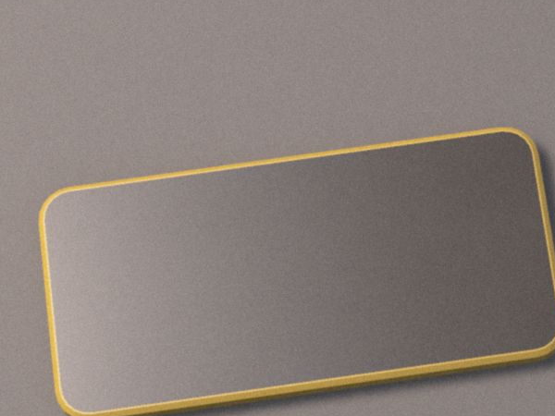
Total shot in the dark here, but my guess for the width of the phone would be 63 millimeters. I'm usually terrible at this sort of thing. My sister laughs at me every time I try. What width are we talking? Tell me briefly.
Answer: Probably around 74 millimeters.
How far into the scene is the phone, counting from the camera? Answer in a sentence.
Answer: It's 798 millimeters away.
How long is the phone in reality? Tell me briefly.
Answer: About 152 millimeters, I think.
